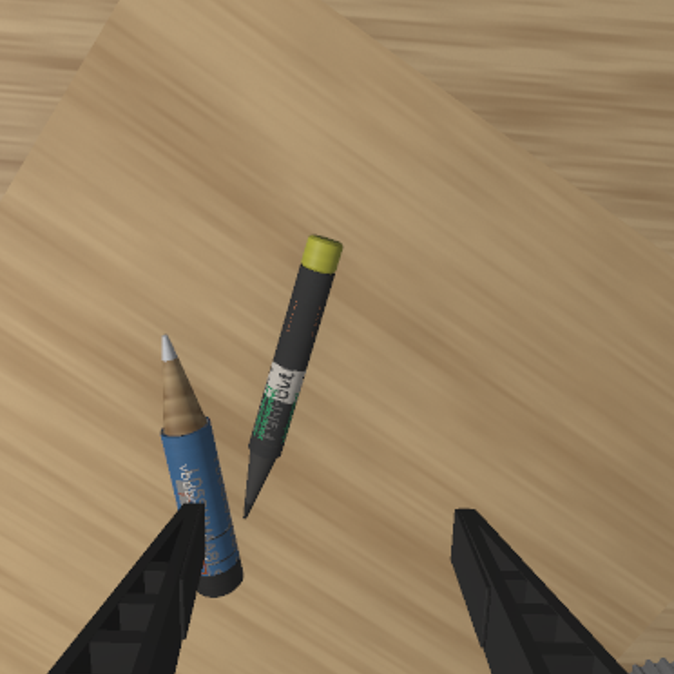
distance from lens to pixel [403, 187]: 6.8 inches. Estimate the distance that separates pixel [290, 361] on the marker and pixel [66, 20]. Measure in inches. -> 4.4 inches
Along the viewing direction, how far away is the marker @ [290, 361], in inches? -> 6.8 inches
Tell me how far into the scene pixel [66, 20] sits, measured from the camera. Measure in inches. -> 6.1 inches
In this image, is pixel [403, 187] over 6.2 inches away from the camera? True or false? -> true
